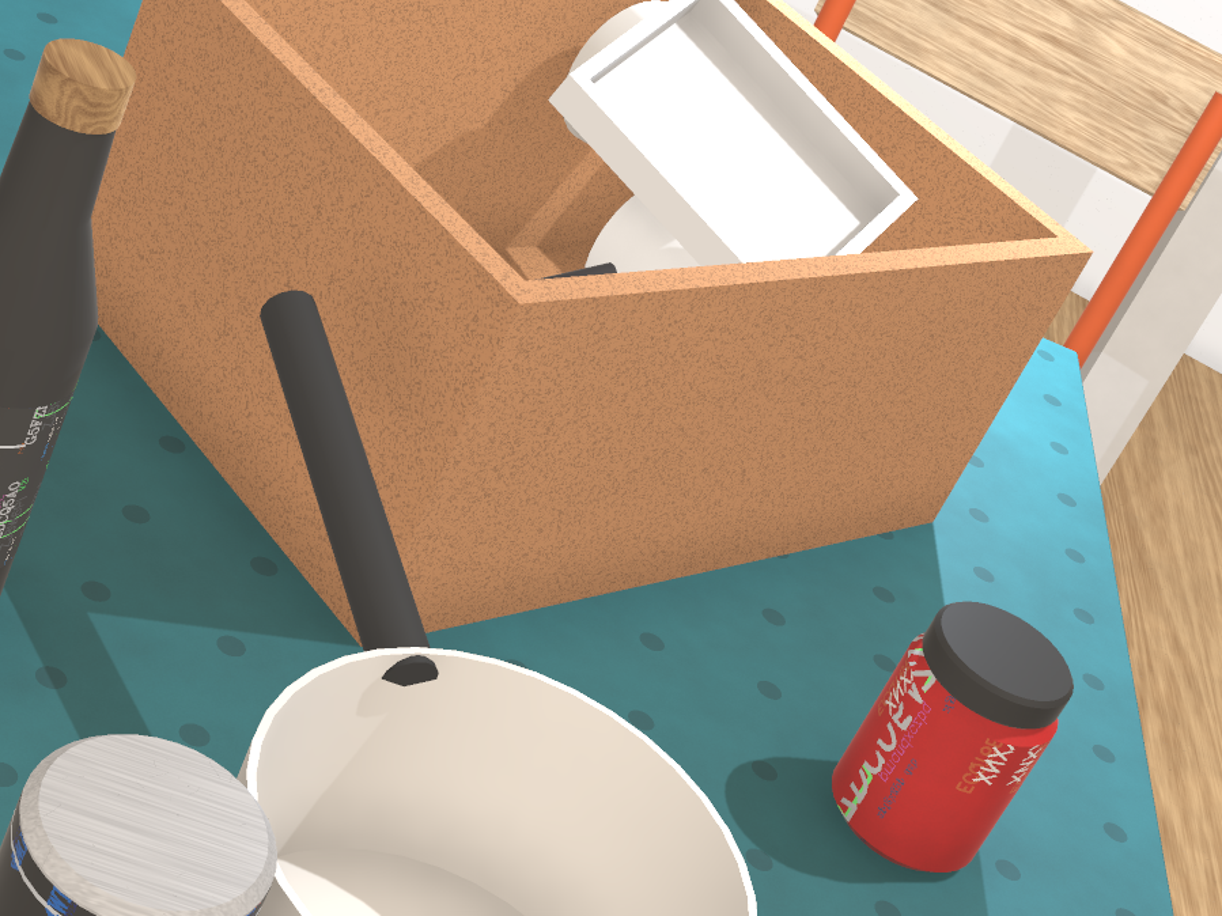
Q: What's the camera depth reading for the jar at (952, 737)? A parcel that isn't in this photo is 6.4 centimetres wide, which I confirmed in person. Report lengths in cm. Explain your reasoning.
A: Real span ≈ 6.5 cm
Edges: (881, 691), (1021, 782)
Apparent span = √((1021 - 881)² + (782 - 691)²) = 167 px
Focal length ≈ 2340 px
Depth = focal length × real span / apparent span = 2340 × 6.5 / 167 = 91.1 cm
